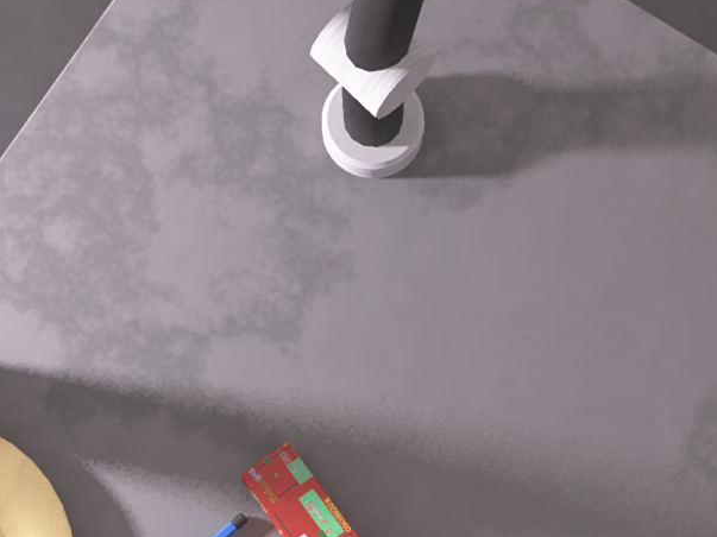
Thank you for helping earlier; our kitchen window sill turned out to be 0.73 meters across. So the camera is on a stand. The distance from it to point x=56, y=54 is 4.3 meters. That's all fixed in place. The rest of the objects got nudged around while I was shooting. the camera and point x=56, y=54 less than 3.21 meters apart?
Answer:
no
